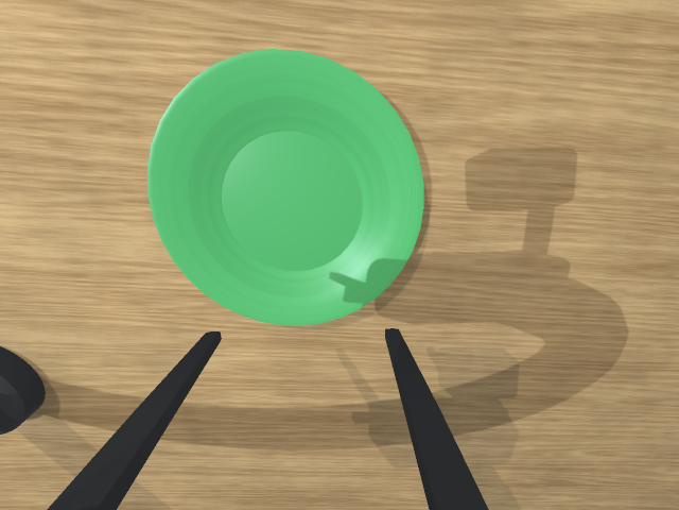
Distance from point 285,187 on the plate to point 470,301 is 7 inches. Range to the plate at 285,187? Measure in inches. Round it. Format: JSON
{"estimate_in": 7}
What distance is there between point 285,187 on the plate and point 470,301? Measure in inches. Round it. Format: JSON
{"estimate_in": 7}
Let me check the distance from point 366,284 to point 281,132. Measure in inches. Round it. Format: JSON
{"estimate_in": 5}
